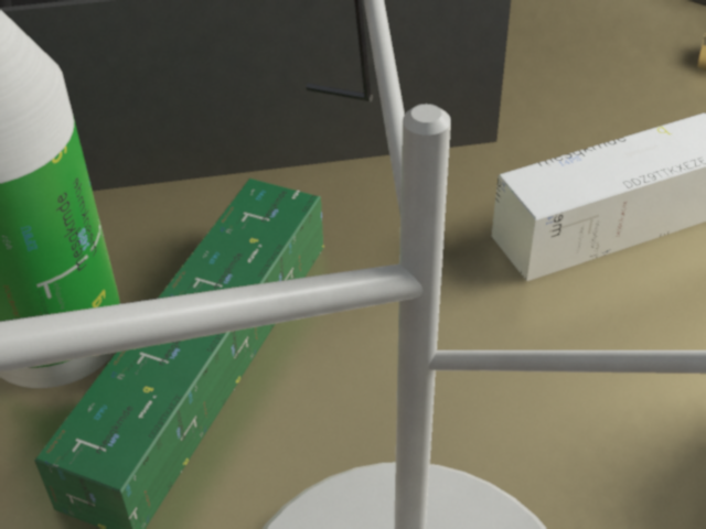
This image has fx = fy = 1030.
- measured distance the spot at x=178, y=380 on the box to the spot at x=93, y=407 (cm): 4
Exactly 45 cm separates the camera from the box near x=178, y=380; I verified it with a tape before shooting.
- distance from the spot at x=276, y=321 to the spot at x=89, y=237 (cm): 25
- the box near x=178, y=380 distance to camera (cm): 45
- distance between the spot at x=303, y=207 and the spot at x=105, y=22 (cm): 14
